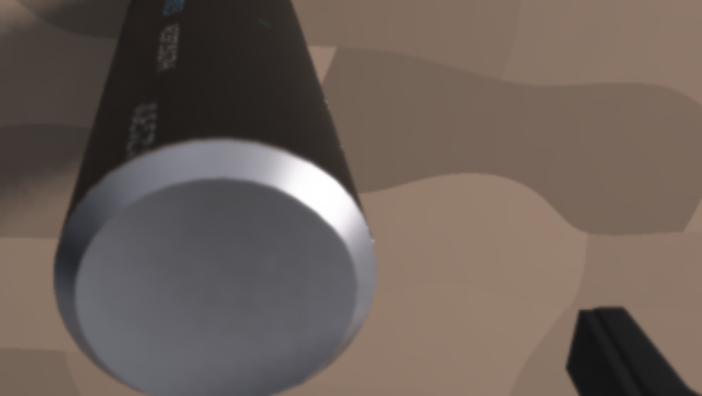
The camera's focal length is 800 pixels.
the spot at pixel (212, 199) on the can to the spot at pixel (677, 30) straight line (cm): 20
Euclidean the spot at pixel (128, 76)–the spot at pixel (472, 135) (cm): 15
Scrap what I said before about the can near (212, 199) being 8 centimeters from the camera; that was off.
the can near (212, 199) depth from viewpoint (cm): 12
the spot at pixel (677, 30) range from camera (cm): 27
